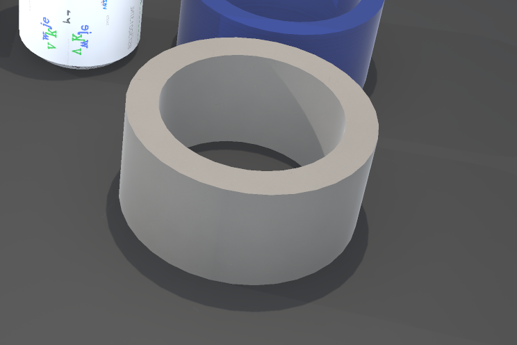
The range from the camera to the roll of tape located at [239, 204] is 16.4 inches.
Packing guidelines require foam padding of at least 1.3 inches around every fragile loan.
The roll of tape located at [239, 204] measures 3.8 inches across.
